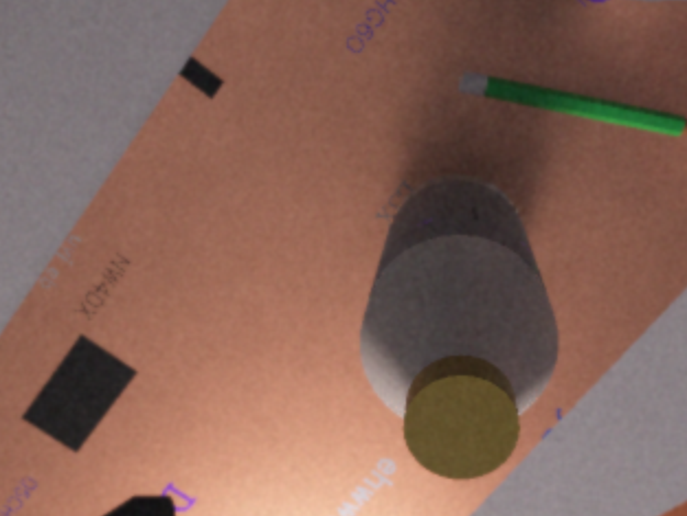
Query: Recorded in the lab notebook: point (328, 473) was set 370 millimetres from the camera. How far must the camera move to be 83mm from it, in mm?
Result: 287mm
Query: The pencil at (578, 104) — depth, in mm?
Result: about 302mm
